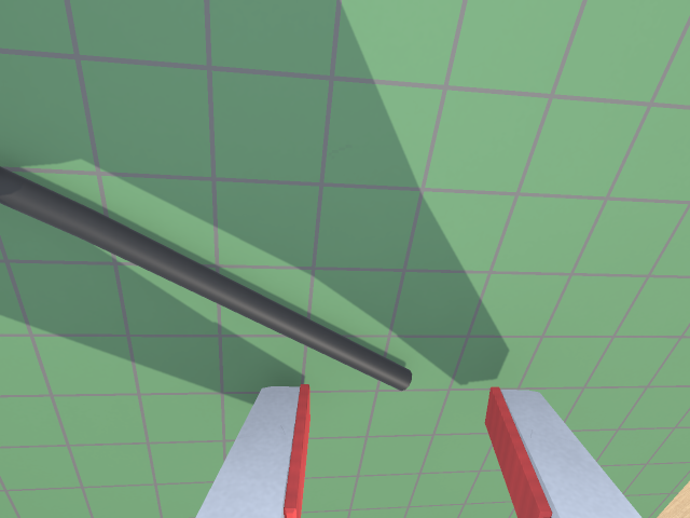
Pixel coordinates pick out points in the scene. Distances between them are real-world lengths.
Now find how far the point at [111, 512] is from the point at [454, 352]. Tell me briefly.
Around 3.2 in, point to point.

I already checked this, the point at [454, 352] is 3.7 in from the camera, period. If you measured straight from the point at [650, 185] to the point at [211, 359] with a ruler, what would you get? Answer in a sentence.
I get 3 in.

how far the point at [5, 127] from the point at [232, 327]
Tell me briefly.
1.6 in

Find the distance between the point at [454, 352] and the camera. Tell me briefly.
3.7 in, as you mentioned.

